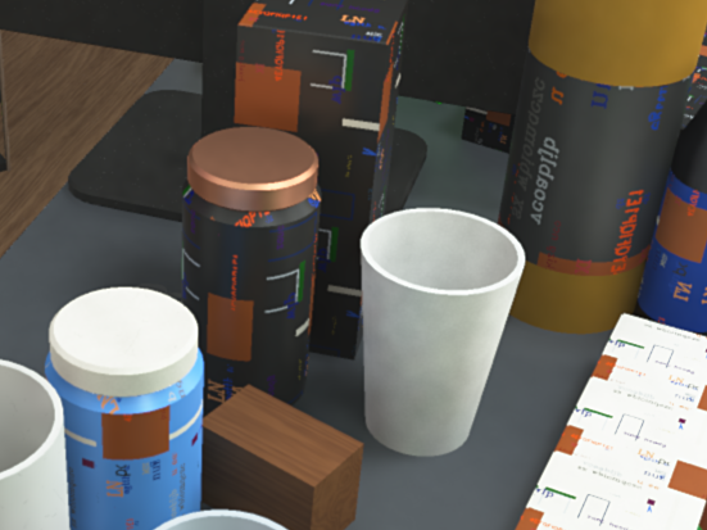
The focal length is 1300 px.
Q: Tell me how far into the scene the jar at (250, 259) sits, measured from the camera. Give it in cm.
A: 61.8 cm
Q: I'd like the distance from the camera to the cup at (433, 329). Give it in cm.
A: 60.6 cm
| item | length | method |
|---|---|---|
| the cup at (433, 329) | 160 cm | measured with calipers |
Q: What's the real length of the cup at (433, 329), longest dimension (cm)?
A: 160 cm can't be right. It looks like about 12.2 cm.
